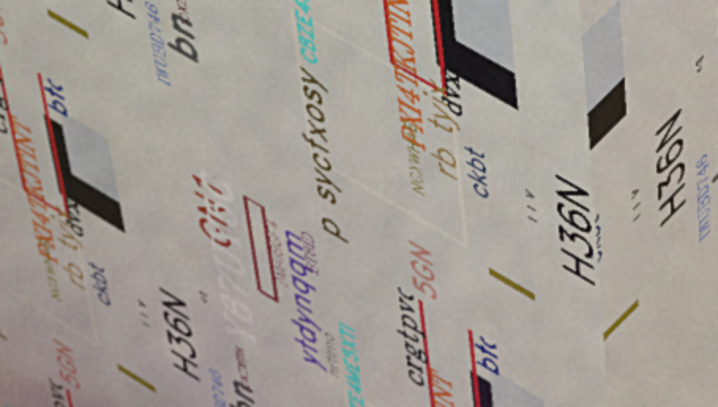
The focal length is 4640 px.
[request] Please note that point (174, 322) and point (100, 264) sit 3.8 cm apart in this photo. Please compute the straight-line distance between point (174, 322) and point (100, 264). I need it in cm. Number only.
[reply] 3.8
